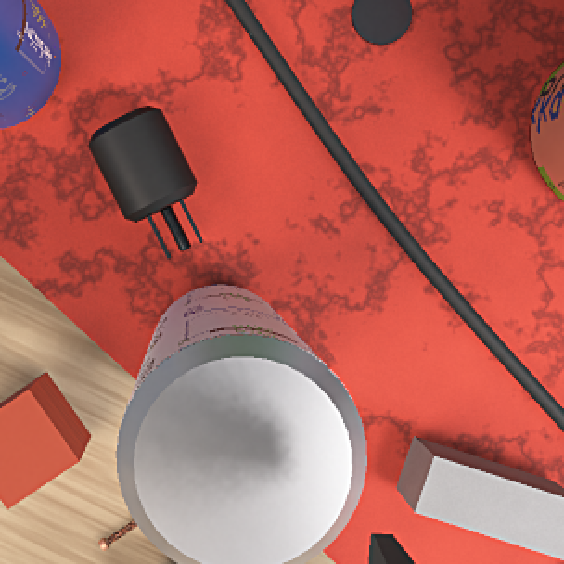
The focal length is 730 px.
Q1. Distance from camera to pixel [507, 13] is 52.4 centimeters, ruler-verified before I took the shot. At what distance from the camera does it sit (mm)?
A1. 524

